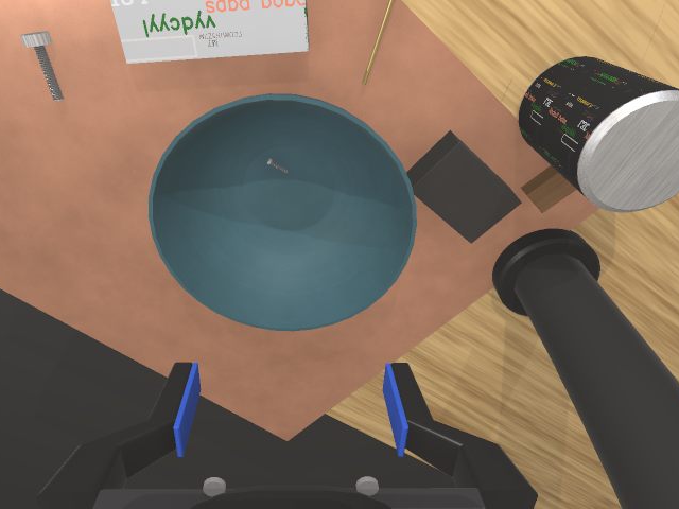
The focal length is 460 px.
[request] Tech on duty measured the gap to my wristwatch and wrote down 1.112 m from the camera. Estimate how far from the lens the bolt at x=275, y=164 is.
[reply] 0.382 m
